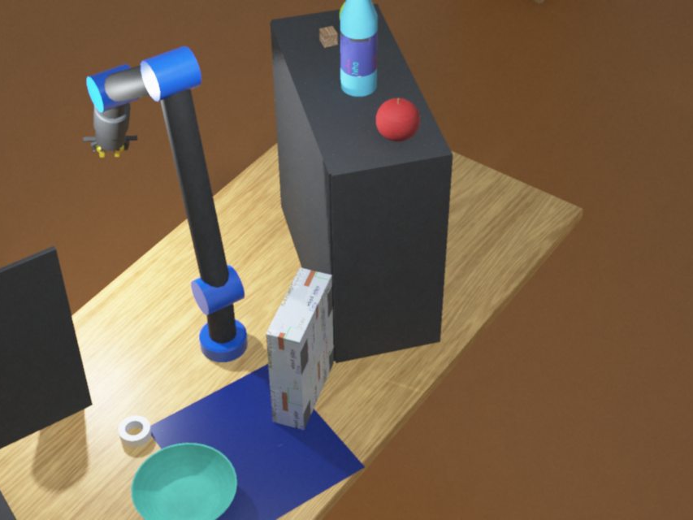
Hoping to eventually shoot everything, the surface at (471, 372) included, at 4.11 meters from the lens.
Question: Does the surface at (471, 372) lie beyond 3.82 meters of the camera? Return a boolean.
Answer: False

